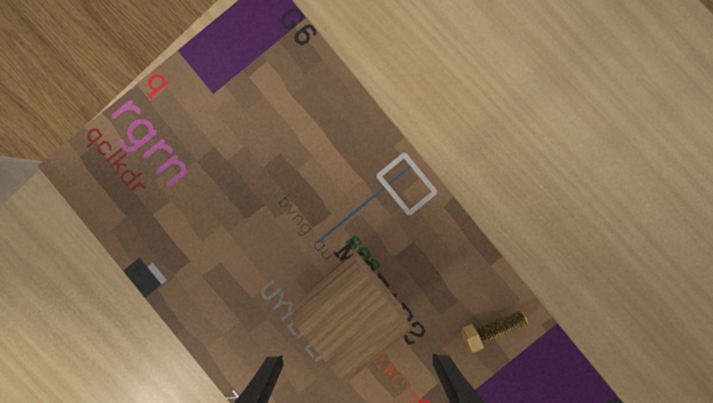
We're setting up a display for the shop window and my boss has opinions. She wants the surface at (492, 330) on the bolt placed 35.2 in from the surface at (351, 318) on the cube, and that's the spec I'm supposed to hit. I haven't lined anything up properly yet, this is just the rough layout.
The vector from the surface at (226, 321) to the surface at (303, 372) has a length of 2.4 in.
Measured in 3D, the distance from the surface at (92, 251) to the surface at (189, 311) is 3.1 in.
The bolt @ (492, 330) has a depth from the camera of 9.5 in.
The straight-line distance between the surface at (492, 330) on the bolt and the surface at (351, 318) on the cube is 3.9 in.
